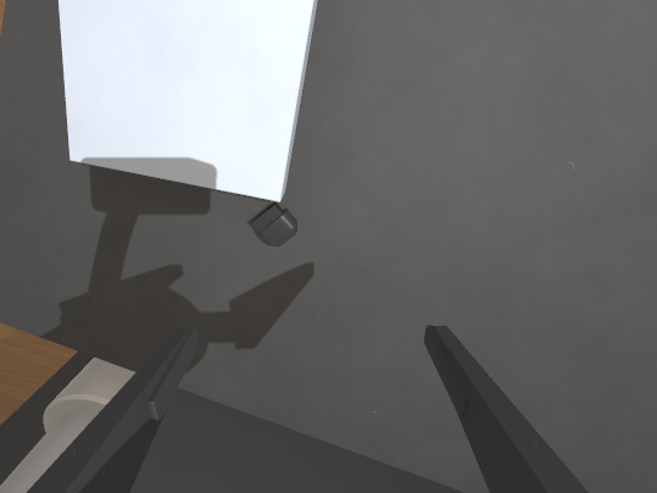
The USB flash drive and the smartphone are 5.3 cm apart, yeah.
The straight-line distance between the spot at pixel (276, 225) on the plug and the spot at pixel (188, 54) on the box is 12 cm.
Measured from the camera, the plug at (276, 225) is 22 cm away.
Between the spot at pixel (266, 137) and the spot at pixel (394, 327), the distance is 20 cm.
